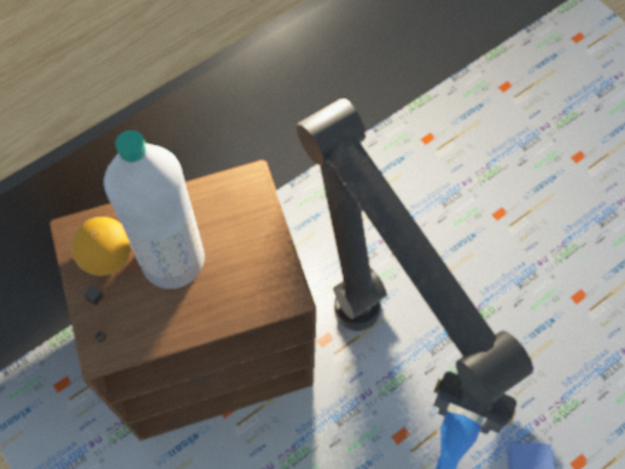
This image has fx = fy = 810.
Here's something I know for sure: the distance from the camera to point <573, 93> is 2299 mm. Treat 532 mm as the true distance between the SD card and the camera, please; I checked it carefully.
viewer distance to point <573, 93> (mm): 2299
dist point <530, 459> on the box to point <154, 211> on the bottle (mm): 1104
